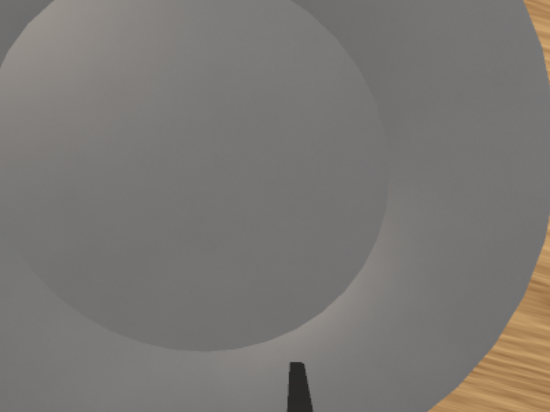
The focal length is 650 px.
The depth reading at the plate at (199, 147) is 8.4in.
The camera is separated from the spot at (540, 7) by 7.5in.
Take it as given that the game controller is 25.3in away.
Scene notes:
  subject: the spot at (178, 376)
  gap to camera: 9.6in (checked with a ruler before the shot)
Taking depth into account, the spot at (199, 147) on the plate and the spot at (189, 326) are 2.7in apart.
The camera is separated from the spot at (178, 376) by 9.6in.
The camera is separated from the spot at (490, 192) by 7.9in.
